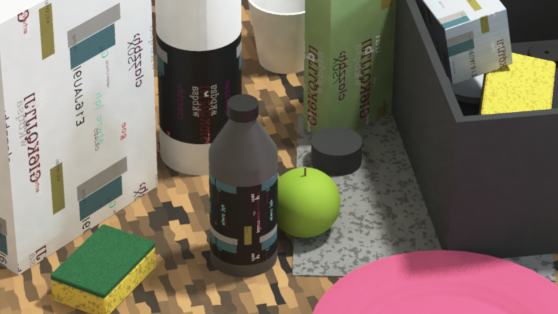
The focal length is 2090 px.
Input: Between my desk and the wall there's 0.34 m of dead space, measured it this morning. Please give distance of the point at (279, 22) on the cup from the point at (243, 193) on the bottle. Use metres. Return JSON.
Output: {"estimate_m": 0.37}
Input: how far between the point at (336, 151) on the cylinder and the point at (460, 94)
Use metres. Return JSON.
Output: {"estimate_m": 0.18}
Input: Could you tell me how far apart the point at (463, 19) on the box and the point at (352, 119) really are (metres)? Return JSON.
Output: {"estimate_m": 0.16}
